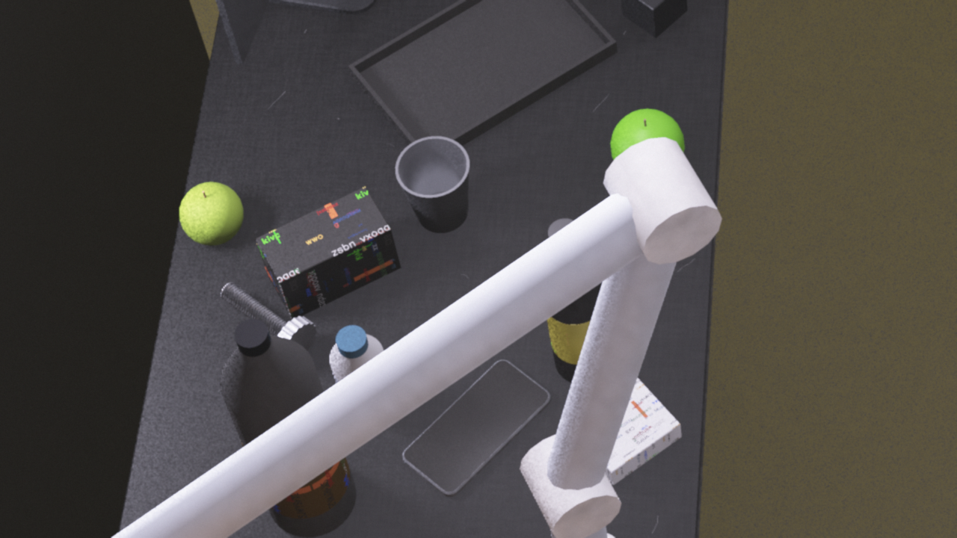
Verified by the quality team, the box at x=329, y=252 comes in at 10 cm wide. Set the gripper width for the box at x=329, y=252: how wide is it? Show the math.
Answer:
Actual span = 10.0 cm (given)
So the width is 10.0 cm.
